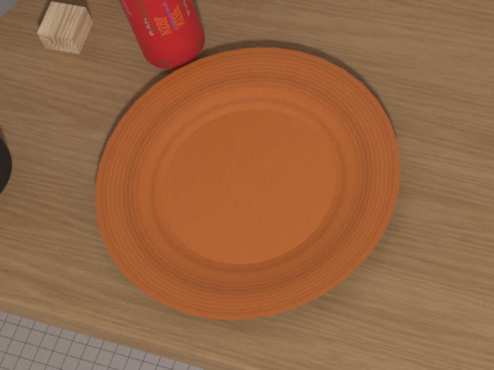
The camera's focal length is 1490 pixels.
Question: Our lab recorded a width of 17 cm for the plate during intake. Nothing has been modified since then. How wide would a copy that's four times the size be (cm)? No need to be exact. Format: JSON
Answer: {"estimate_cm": 68}

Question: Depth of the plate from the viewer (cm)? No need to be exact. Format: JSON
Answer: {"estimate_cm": 83}

